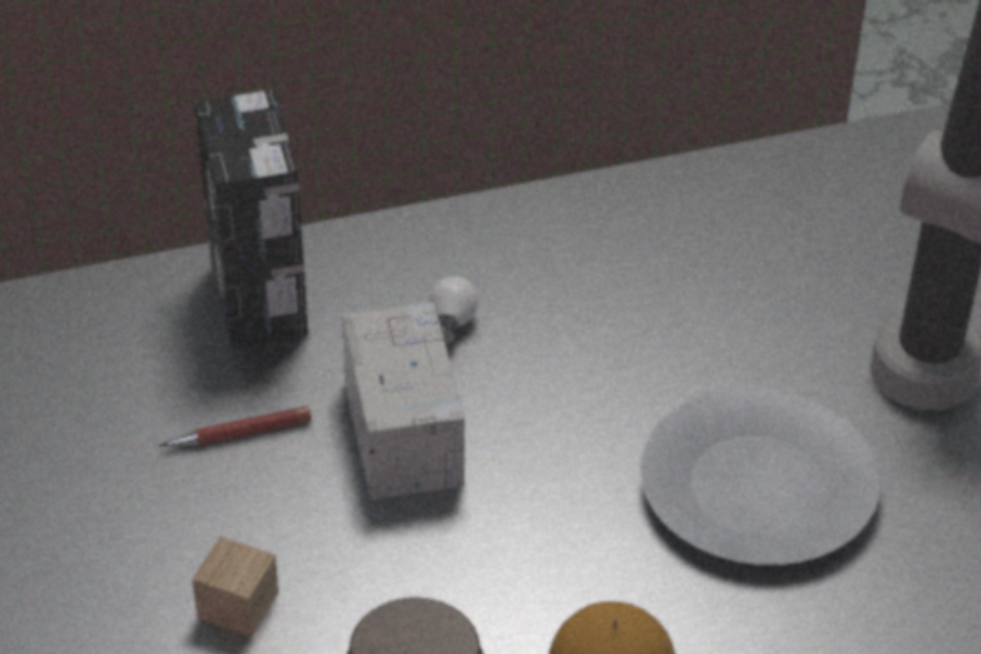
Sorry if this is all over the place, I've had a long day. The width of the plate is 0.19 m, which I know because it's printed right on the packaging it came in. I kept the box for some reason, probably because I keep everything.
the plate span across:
0.19 m
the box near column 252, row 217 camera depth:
1.93 m
